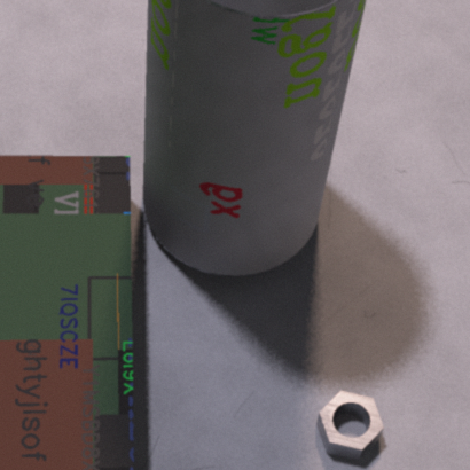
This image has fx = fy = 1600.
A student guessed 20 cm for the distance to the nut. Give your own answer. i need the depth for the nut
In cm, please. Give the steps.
Actual span ~ 1.8 cm
Endpoints: (317, 417), (381, 433)
Span in pixels = sqrt((381 - 317)**2 + (433 - 417)**2) = 66 px
Distance from the camera = focal length * actual span / span in pixels = 1600 * 1.8 / 66 = 43.6 cm
